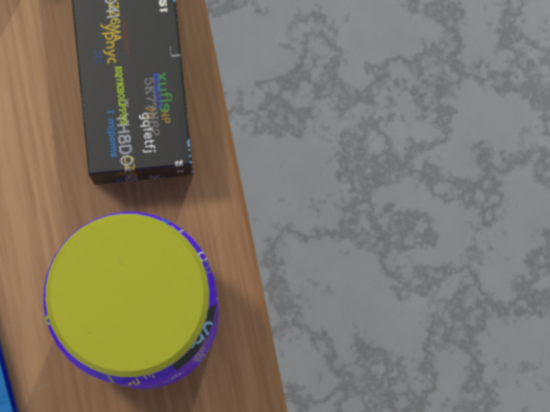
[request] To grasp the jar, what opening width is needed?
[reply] 6.8 centimetres
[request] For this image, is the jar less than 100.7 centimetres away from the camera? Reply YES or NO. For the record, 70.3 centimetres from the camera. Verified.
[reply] YES
